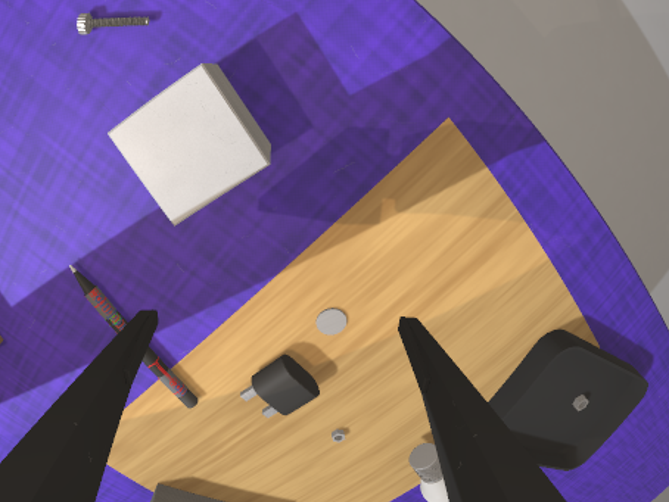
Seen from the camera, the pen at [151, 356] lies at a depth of 27 cm.
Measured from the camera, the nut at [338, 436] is 33 cm away.
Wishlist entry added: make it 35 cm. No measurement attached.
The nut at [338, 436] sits 33 cm from the camera.
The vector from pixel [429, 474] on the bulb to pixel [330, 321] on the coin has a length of 16 cm.
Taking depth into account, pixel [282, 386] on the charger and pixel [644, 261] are 165 cm apart.
